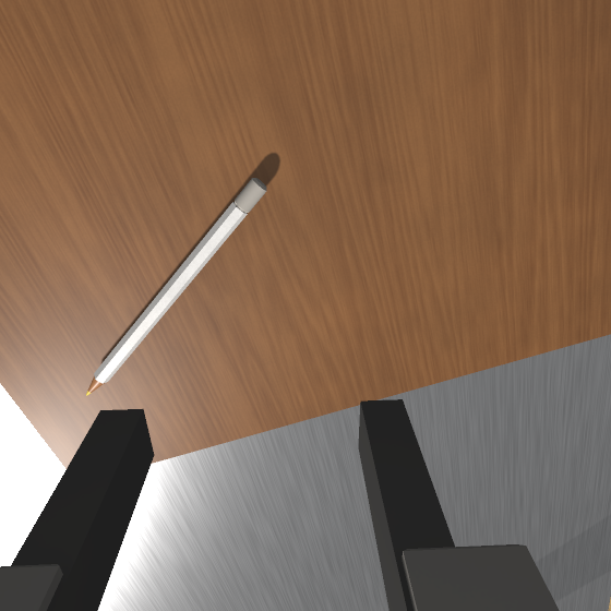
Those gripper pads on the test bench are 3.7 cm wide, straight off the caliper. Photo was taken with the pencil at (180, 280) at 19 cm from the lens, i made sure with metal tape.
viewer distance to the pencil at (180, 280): 19 cm
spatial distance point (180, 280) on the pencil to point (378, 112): 11 cm
